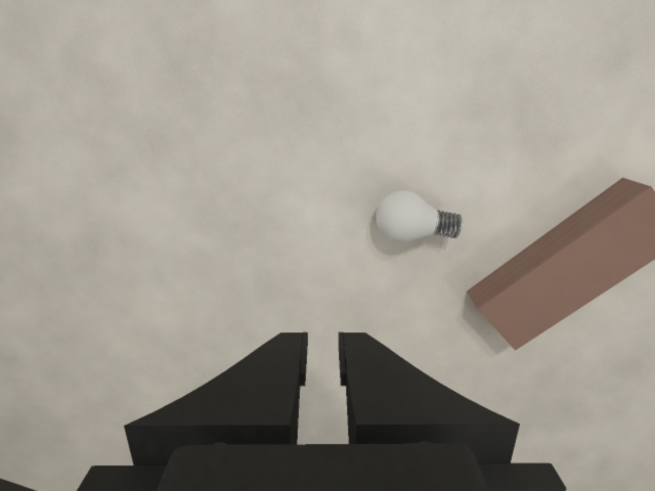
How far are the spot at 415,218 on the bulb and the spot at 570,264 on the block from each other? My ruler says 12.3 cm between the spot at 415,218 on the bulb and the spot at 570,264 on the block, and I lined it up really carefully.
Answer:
As the crow flies, the spot at 415,218 on the bulb to the spot at 570,264 on the block is 12.3 cm.
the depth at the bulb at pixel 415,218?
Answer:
The camera is separated from the bulb at pixel 415,218 by 27.5 cm.
